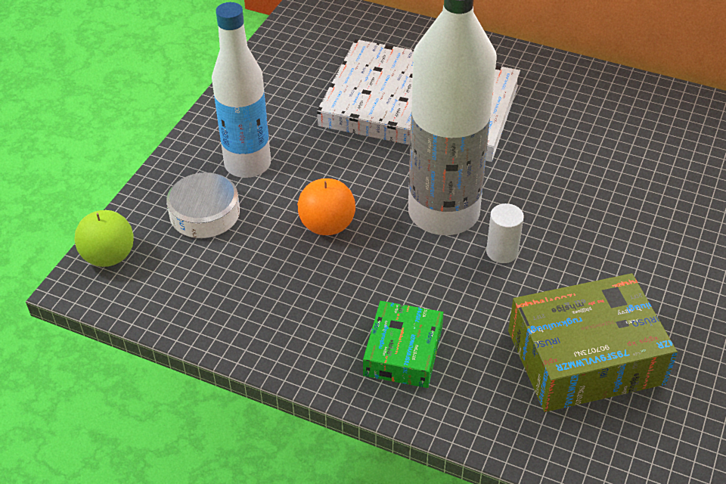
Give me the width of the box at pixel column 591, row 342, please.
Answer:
approximately 149 millimeters
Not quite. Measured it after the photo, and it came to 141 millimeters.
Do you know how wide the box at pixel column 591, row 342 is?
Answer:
141 millimeters
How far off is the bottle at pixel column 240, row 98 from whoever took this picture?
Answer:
approximately 1154 millimeters
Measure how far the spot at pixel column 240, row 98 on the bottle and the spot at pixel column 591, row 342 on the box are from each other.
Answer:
approximately 463 millimeters
